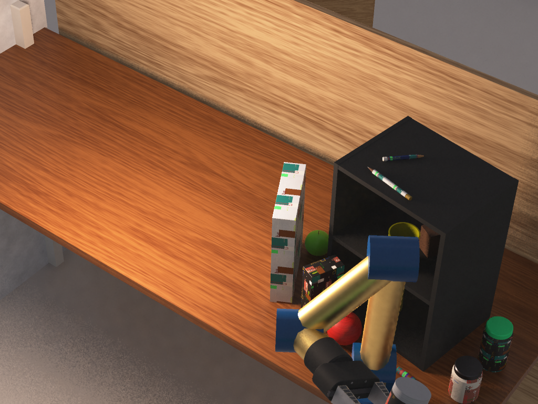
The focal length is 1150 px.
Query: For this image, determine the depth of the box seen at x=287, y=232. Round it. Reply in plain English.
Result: Relative to the camera, the box seen at x=287, y=232 sits at a depth of 263 cm.
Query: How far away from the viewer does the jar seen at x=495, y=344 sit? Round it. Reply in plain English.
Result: Measured from the camera, the jar seen at x=495, y=344 is 256 cm away.
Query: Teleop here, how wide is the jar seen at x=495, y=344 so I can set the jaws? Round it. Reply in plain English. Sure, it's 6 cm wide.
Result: Width-wise, the jar seen at x=495, y=344 comes in at 6 cm.
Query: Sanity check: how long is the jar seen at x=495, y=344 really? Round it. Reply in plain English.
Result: The true length of the jar seen at x=495, y=344, not its pixel size, is 13 cm.
